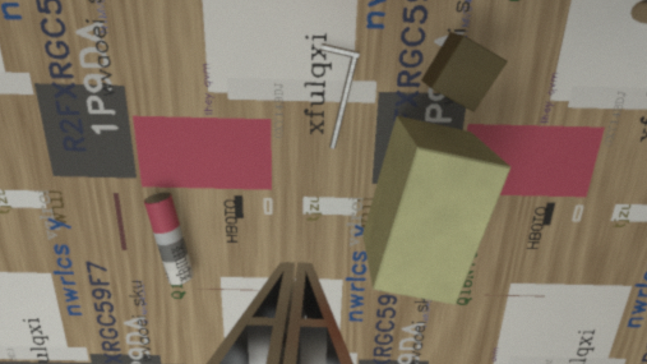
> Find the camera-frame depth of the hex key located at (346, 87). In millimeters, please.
~278 millimetres
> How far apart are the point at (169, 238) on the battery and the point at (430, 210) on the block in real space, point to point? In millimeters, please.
~176 millimetres
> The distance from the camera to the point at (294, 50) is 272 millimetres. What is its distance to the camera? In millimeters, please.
272 millimetres
